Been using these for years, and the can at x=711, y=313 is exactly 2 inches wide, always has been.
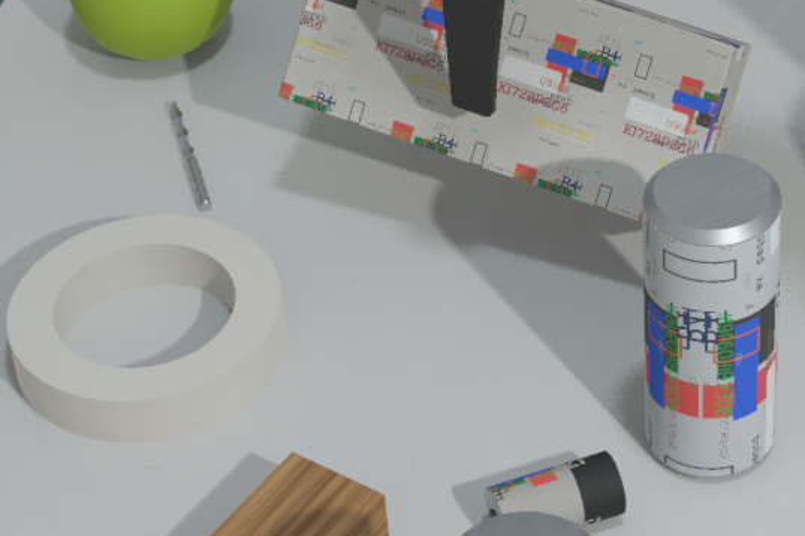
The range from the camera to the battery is 40 inches.
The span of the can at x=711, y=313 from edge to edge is 2 inches.
